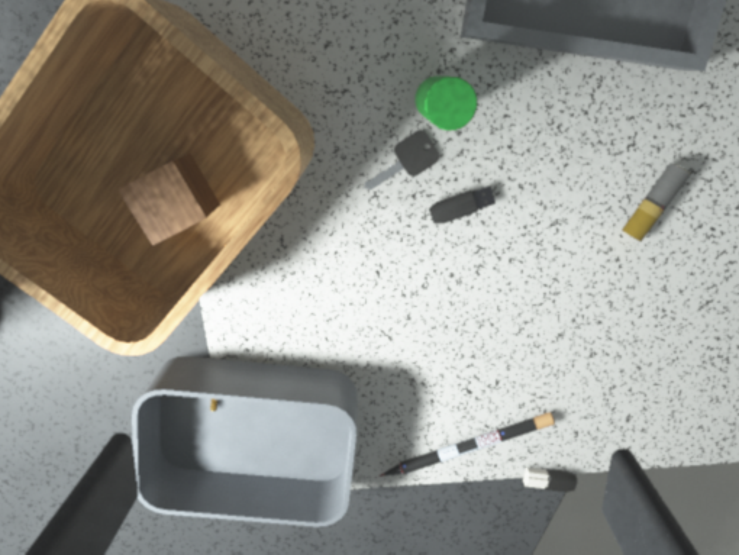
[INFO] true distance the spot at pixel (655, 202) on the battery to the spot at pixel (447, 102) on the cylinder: 16 cm.
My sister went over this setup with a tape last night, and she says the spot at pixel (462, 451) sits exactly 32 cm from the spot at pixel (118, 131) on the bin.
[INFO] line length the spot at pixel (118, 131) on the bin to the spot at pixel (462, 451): 32 cm.
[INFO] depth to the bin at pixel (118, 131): 38 cm.
